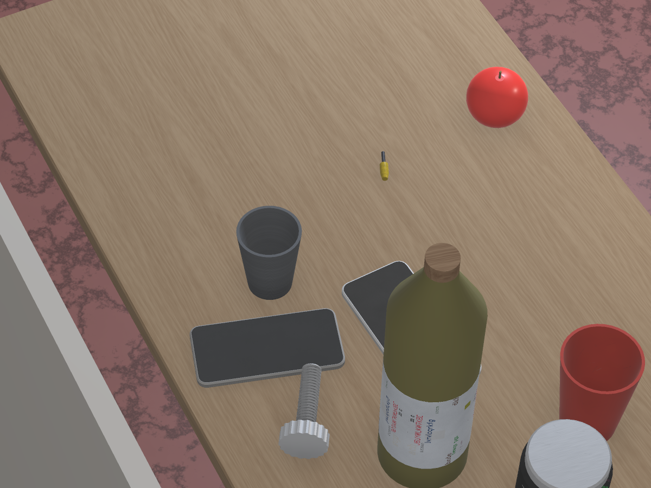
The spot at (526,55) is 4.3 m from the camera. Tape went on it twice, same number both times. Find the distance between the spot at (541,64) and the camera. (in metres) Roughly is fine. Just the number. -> 4.3
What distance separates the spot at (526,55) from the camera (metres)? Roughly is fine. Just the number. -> 4.3
